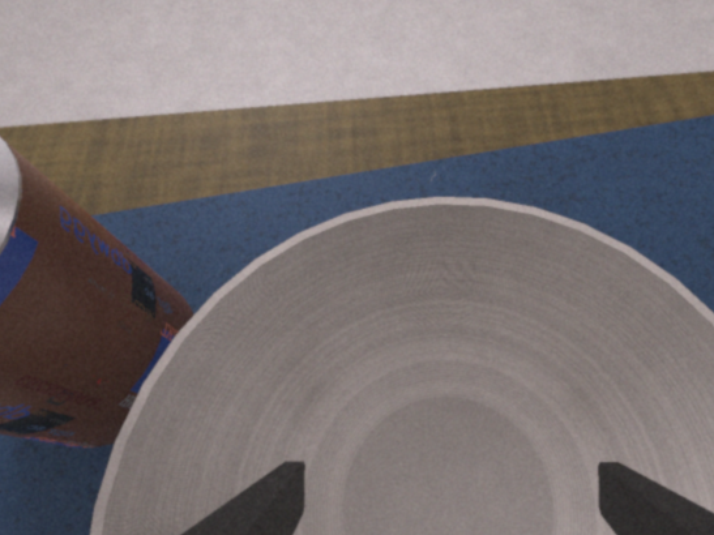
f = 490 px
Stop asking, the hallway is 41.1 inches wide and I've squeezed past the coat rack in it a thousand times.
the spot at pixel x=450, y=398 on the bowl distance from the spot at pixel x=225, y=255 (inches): 4.9
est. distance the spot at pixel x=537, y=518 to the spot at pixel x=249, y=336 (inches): 4.8
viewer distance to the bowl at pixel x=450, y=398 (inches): 7.5
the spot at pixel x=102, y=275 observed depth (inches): 6.2
